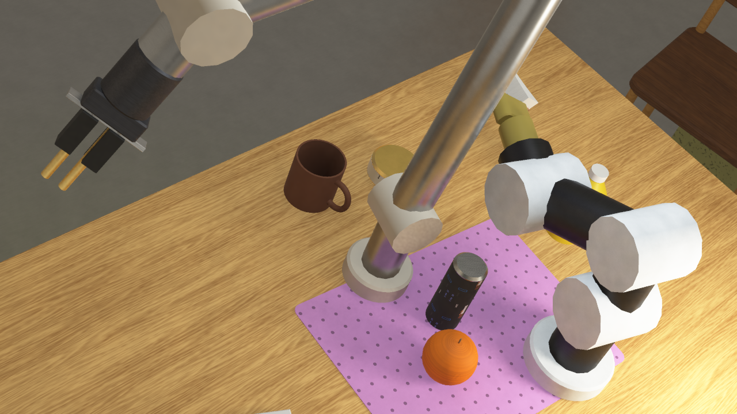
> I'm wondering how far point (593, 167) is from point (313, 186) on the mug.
0.45 m
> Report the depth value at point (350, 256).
1.77 m
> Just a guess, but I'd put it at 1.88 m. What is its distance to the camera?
1.77 m
